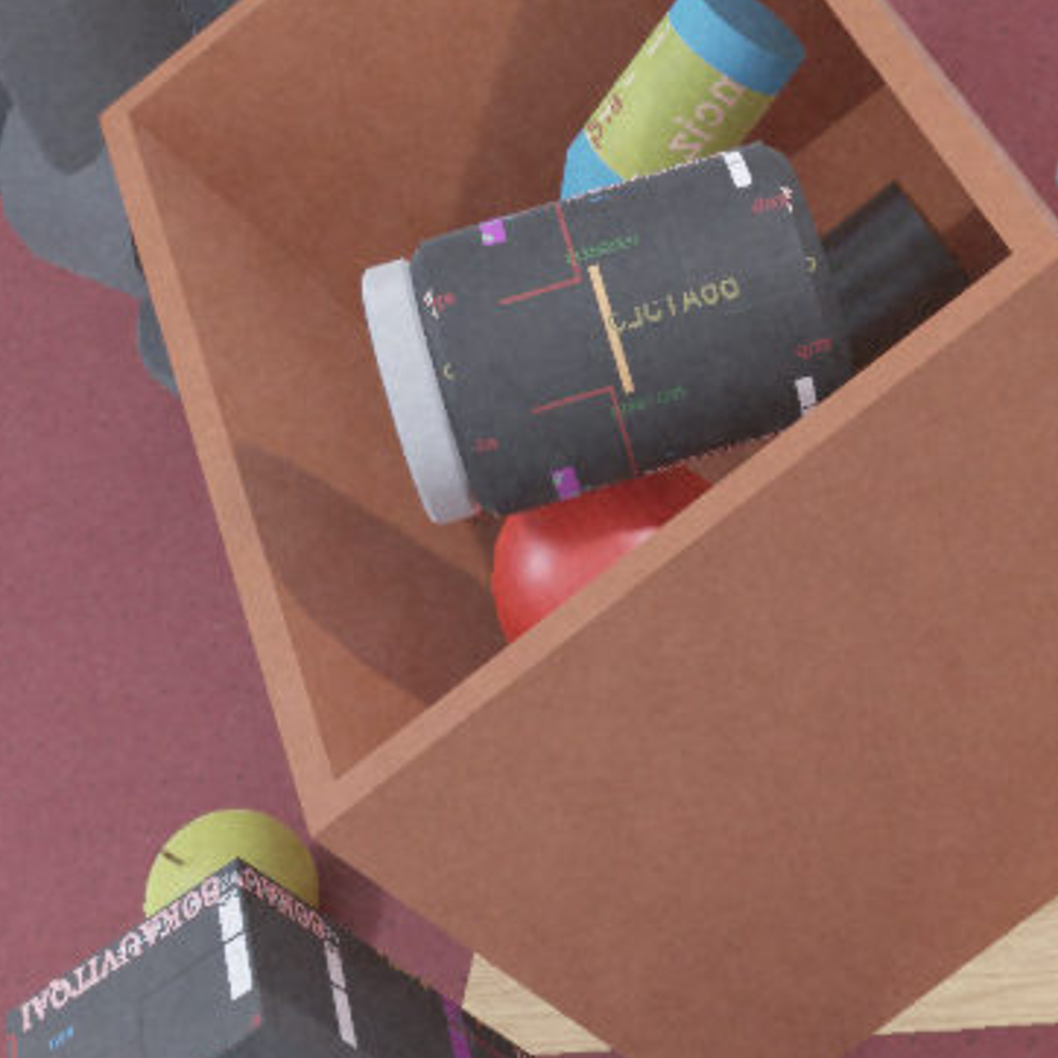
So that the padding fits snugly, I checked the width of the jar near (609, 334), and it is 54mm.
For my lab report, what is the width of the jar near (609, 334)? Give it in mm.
54
